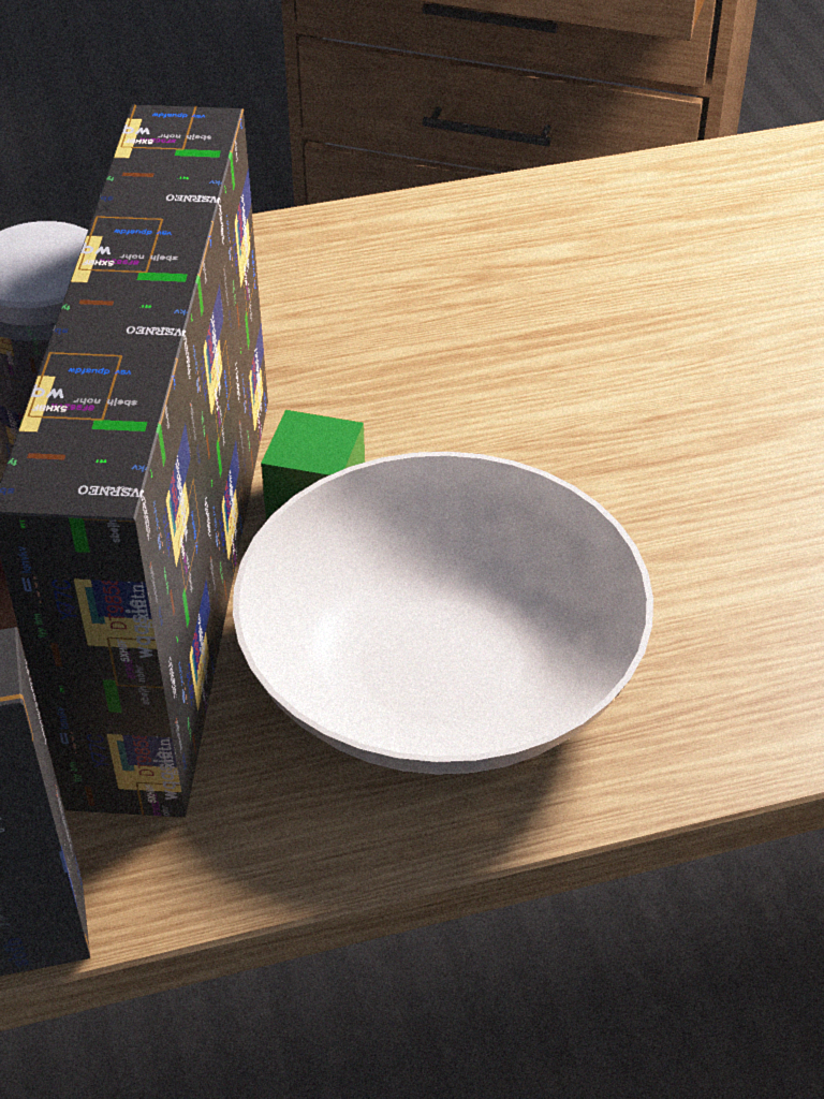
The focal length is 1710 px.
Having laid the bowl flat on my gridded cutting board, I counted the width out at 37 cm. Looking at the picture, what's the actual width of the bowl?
37 cm

